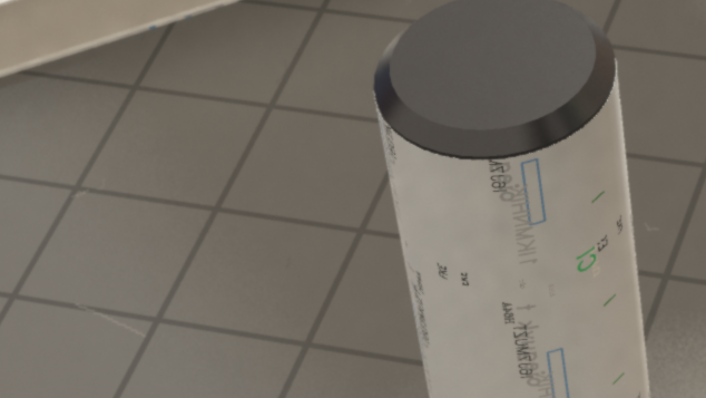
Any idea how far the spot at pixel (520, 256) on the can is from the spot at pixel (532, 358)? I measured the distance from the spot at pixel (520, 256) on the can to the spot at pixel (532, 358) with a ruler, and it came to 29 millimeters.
29 millimeters
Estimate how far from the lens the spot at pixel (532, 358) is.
About 559 millimeters
